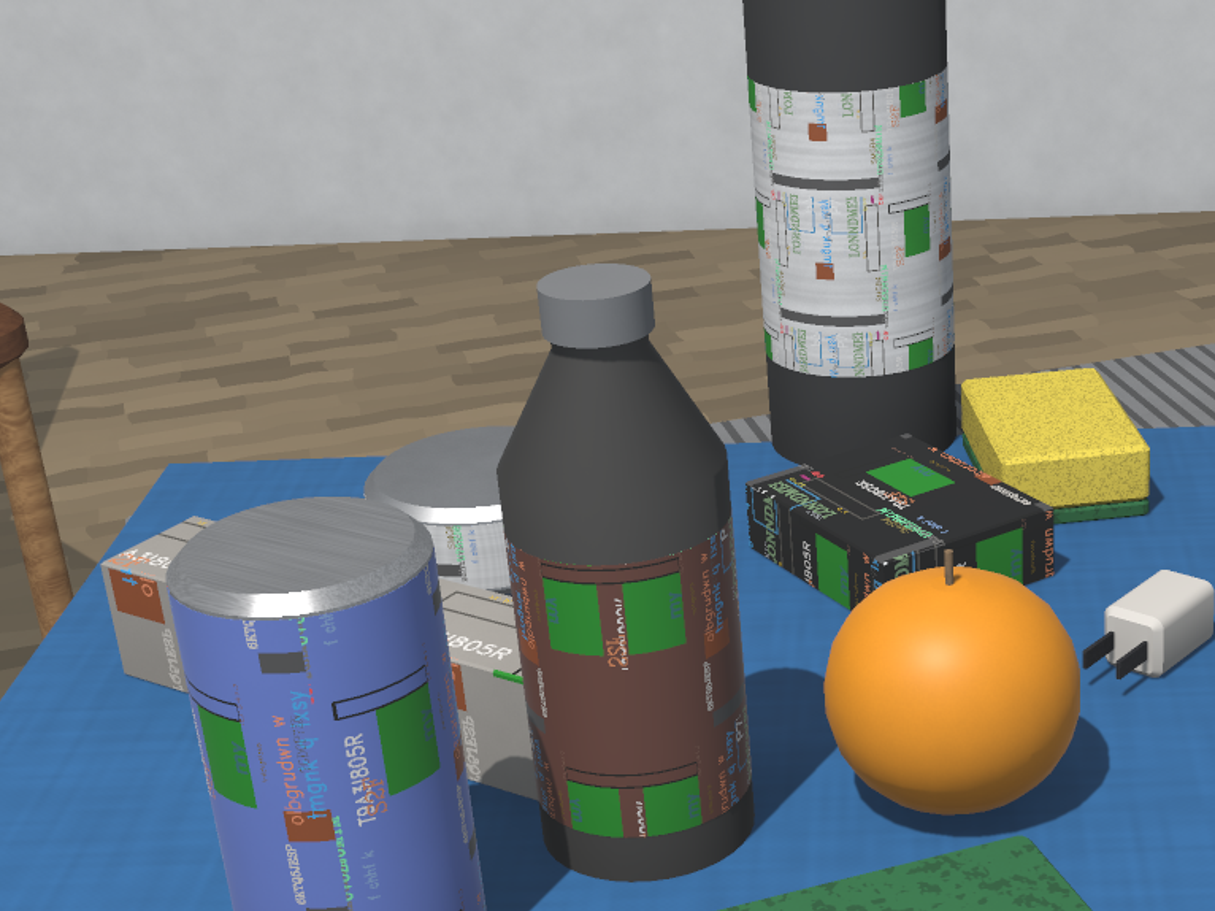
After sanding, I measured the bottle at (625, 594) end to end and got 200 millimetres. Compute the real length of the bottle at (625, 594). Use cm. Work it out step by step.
Physical size = 20.0 cm (your figure)
Answer: 20.0 cm
